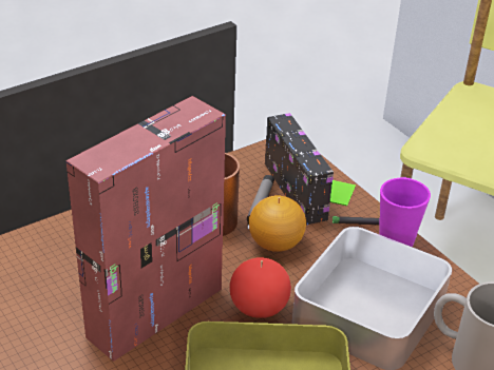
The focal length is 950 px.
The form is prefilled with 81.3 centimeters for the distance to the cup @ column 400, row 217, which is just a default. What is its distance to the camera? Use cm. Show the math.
True span ~ 9.0 cm
Edge pixels: (389, 237), (410, 179)
Span in the image = sqrt((410 - 389)**2 + (237 - 179)**2) = 62 px
Distance from the camera = focal length * true span / span in the image = 950 * 9.0 / 62 = 137.9 cm
